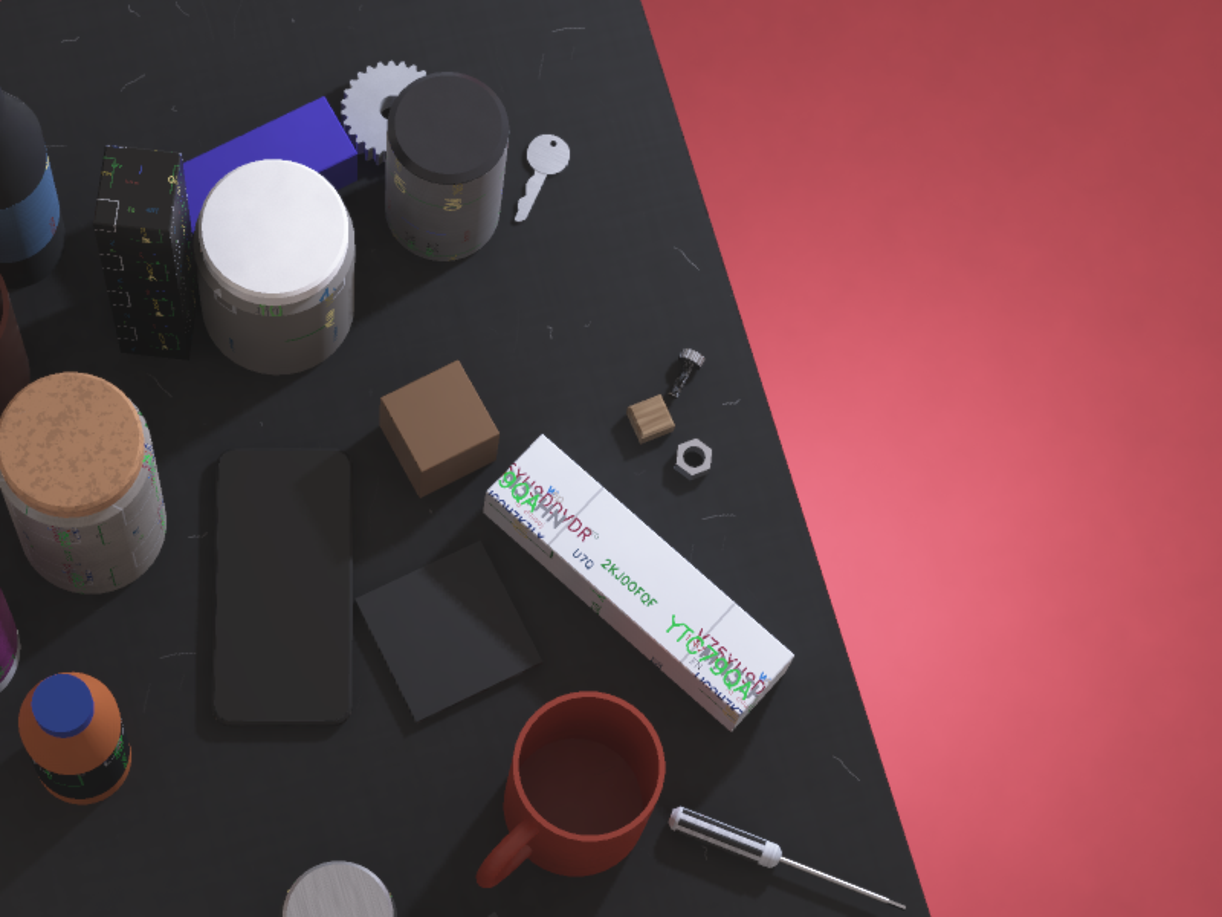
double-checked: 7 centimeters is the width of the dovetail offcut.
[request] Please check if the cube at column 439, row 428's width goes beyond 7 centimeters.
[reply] No
